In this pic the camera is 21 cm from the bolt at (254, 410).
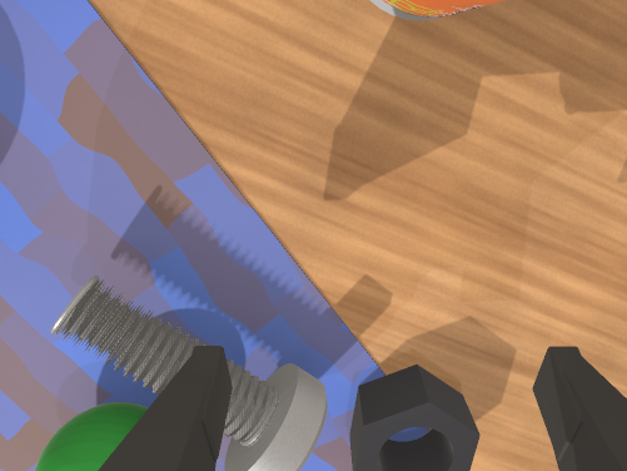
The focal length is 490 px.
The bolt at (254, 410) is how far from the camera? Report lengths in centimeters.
21 cm.
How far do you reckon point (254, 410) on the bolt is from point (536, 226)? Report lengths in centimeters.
15 cm.
